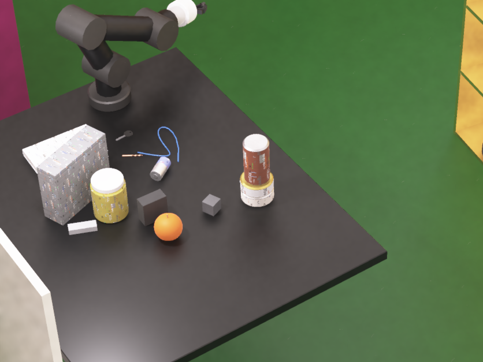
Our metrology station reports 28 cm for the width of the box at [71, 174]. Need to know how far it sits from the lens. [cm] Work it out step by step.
Real size = 28.0 cm (your figure)
Edge pixels: (42, 202), (106, 146)
Apparent size = √((106 − 42)² + (202 − 146)²) = 85 px
Focal length ≈ 1500 px
Depth = focal length × real size ÷ apparent size = 1500 × 28.0 ÷ 85 = 494.1 cm
